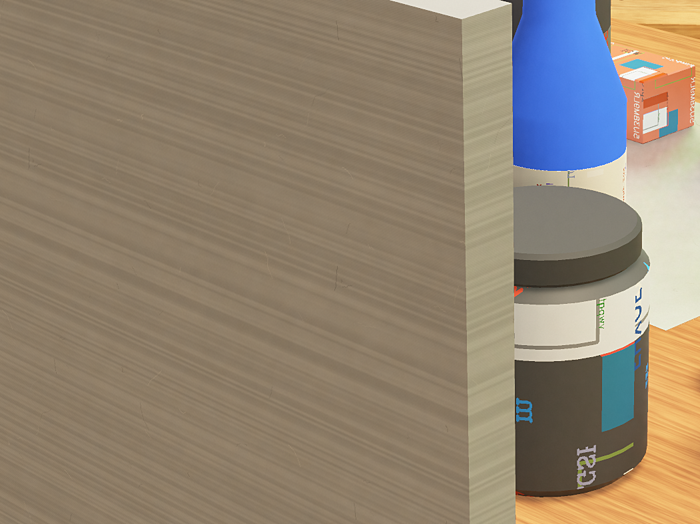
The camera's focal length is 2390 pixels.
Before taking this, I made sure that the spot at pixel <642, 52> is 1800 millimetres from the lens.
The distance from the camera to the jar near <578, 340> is 1220 millimetres.
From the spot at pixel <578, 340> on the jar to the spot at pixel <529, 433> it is 58 millimetres.
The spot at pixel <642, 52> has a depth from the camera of 1800 millimetres.
